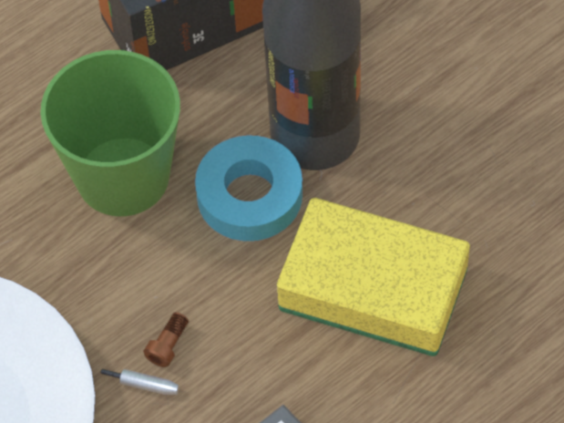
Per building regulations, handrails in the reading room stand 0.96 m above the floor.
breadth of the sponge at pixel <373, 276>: 0.08 m
